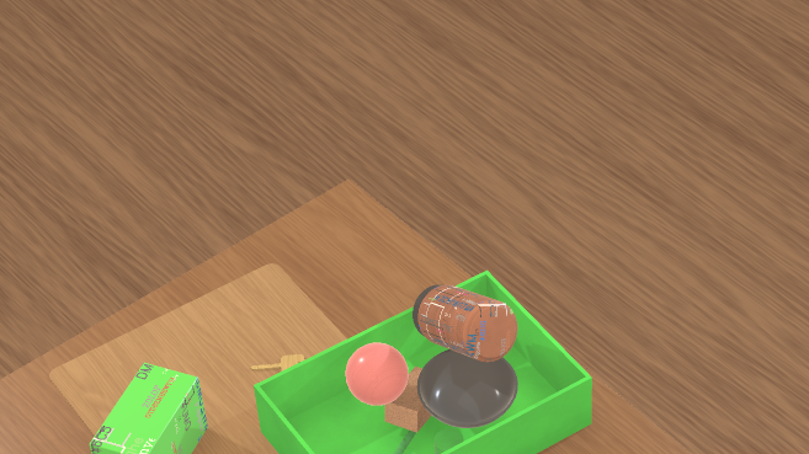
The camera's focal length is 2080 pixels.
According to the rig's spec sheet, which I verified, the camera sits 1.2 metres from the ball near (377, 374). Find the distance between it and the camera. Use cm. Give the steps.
Depth = 120.0 cm (your figure)
There's nothing to calculate: the depth is 120.0 cm.
